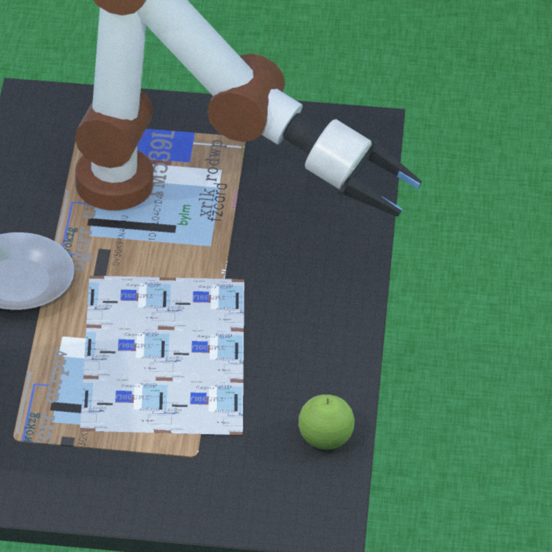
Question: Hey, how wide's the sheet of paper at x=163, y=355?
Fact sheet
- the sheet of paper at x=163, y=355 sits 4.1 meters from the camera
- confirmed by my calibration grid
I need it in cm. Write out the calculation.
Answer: Distance = 410.0 cm (given)
Opposite edges: (84, 353), (243, 357)
Size in pixels = √((243 − 84)² + (357 − 353)²) = 159 px
Focal length ≈ 3340 px
Physical size = distance × size in pixels ÷ focal length = 410.0 × 159 ÷ 3340 = 19.5 cm
